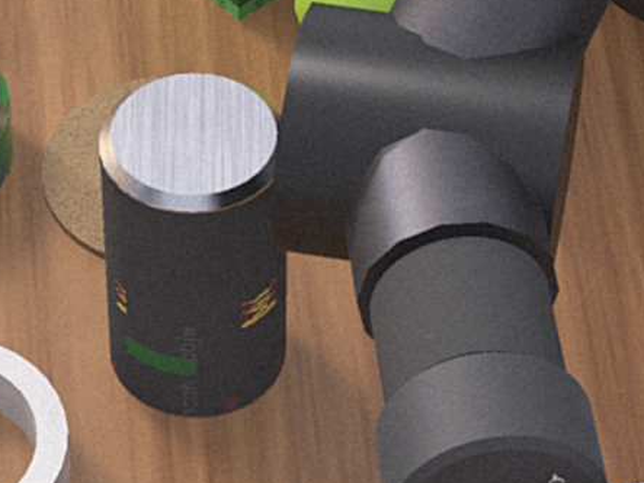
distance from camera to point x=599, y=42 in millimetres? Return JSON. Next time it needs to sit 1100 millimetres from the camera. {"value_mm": 1379}
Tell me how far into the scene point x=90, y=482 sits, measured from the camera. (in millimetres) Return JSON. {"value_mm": 1226}
